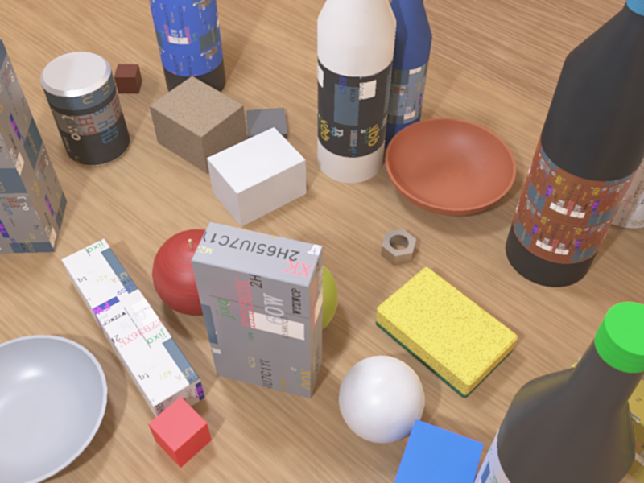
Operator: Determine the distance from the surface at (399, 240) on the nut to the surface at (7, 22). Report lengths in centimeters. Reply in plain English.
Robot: About 65 cm, straight-line.
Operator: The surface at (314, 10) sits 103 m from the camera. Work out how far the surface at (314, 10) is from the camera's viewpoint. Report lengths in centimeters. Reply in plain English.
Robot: That 103 m doesn't fit this picture. I'd estimate 103 cm.
